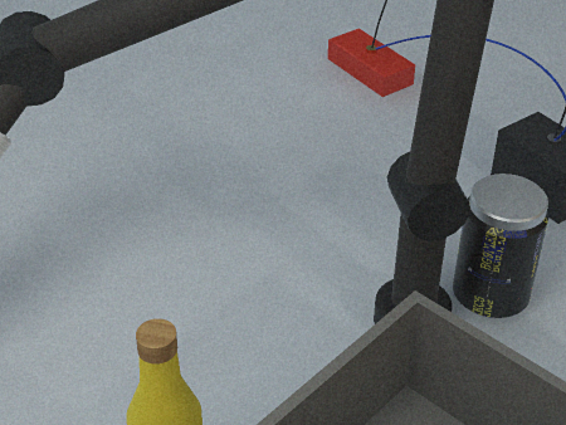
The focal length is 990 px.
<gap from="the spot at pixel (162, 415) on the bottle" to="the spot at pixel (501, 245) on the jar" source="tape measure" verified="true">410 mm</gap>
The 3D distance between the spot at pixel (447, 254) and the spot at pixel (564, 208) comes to 157 mm.
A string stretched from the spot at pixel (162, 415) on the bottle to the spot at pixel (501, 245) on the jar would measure 410 mm.
